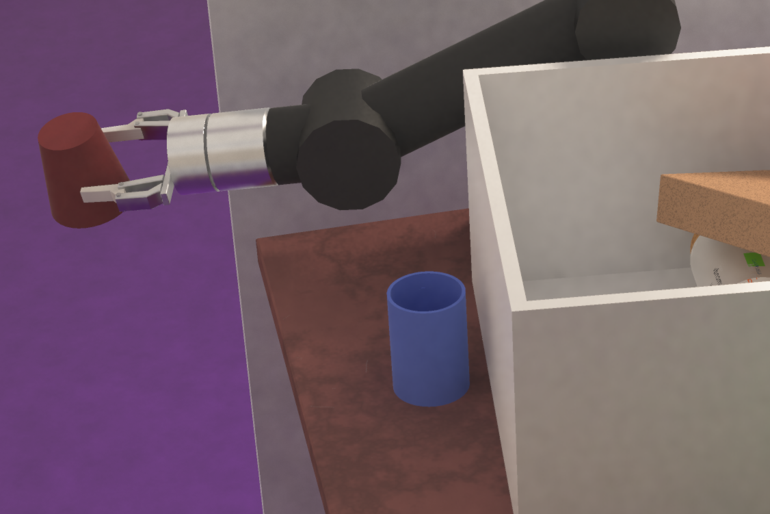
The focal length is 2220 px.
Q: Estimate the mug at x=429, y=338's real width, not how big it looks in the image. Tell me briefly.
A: 0.07 m
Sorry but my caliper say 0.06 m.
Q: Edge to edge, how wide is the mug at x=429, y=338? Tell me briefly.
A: 0.06 m, as you mentioned.
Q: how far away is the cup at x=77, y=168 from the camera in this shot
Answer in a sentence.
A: The camera is 1.88 m from the cup at x=77, y=168.
